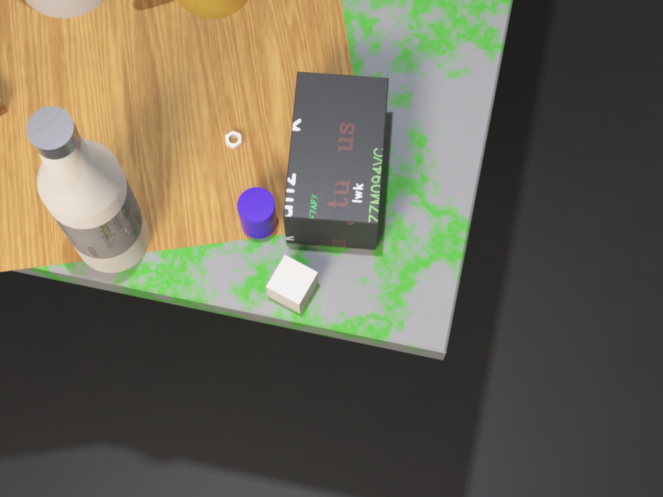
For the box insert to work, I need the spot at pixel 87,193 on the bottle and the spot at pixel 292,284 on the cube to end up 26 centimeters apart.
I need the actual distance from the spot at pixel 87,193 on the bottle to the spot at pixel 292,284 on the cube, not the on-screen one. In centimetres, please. 19.1
